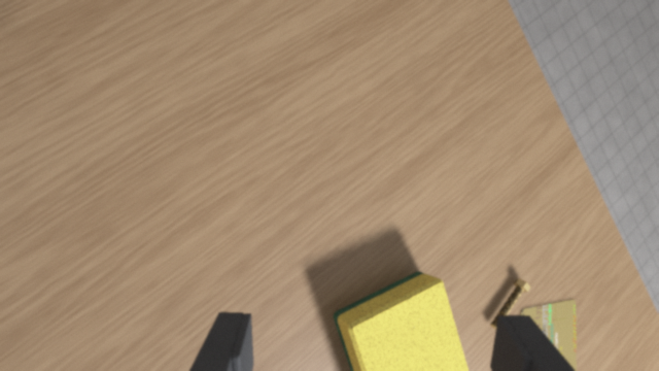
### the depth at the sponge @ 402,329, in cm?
24.7 cm

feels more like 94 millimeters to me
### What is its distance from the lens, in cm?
24.7 cm

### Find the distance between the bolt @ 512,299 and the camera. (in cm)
30 cm

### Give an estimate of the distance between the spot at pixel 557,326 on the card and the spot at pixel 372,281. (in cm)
16.1 cm

